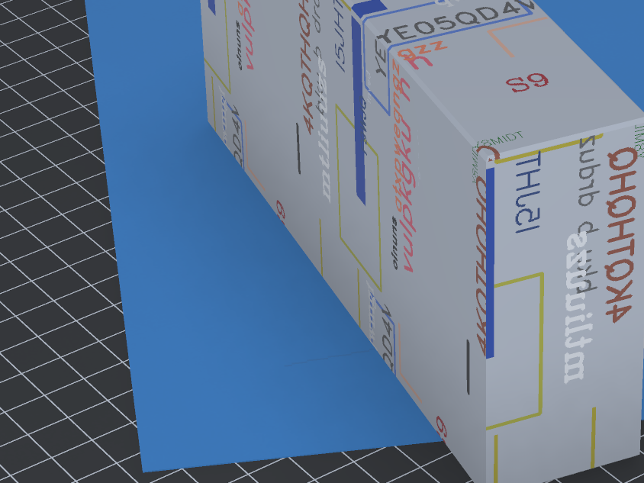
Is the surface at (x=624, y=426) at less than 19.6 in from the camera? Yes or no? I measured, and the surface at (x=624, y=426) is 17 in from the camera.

yes

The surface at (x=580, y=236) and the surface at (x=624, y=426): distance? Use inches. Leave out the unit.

1.5

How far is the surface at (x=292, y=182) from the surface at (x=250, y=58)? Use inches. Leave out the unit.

0.9

